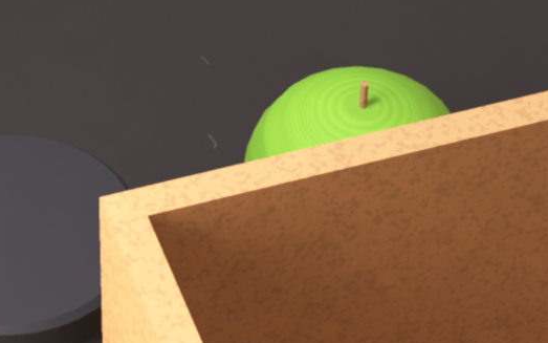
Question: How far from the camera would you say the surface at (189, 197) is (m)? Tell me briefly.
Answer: Roughly 0.745 meters from the viewpoint.

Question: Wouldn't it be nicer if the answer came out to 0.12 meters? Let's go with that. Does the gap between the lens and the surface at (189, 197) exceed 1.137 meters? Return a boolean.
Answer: false

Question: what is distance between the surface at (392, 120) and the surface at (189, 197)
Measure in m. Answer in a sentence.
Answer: My estimate is 0.239 meters.

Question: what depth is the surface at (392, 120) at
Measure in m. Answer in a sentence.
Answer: It's roughly 0.976 meters from the lens.

